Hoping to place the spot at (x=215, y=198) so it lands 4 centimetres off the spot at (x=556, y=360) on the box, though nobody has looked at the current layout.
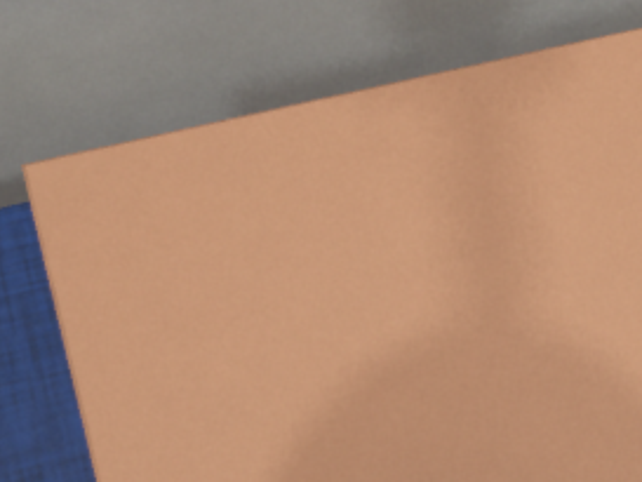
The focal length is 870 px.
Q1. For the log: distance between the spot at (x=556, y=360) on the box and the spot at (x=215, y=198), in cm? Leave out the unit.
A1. 7.1

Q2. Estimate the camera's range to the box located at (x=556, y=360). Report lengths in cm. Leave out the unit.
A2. 16.2

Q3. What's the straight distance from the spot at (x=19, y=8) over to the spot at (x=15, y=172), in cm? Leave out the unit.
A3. 10.9

